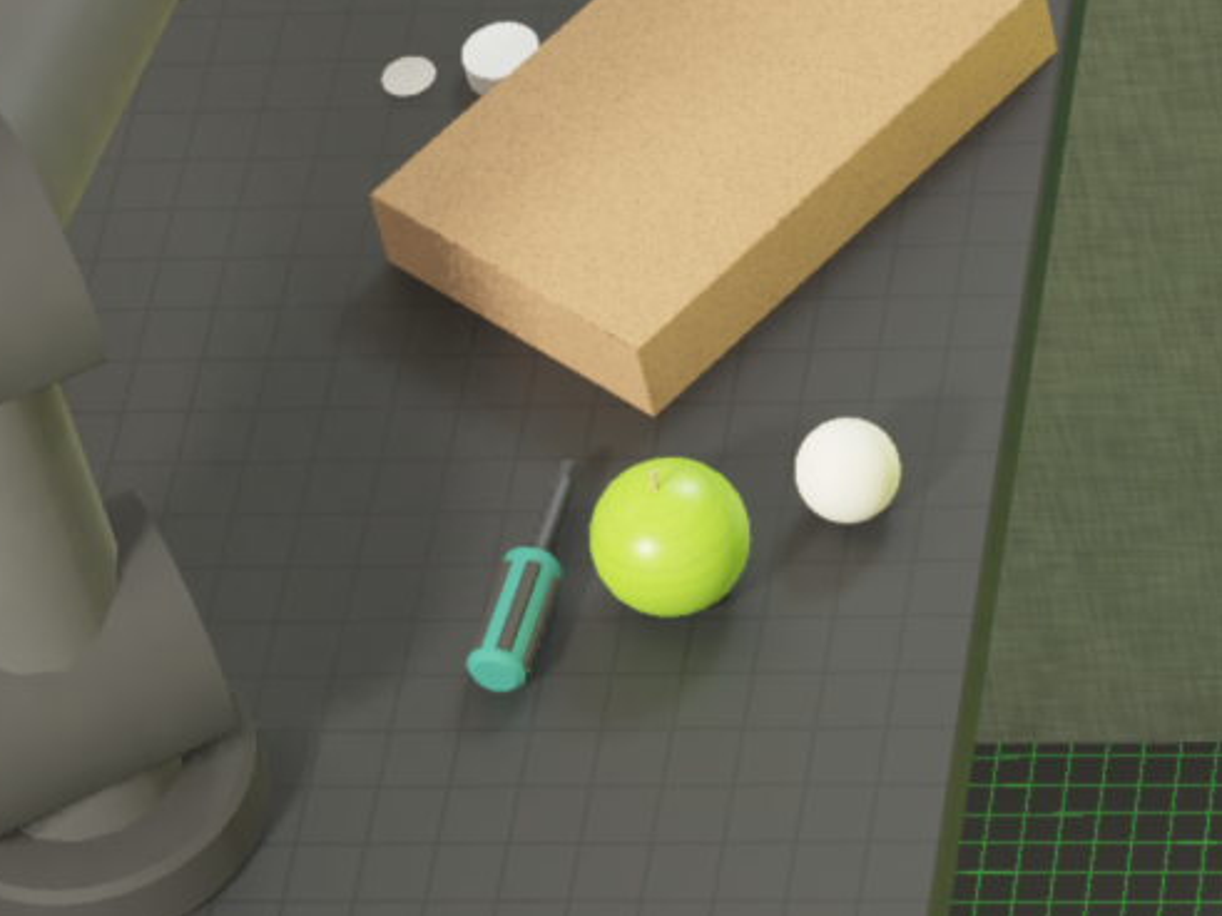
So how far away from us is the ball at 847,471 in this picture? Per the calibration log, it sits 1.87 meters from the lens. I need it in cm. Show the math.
Distance from the camera ~ 187.0 cm (given)
No estimate is needed, so the answer is 187.0 cm.
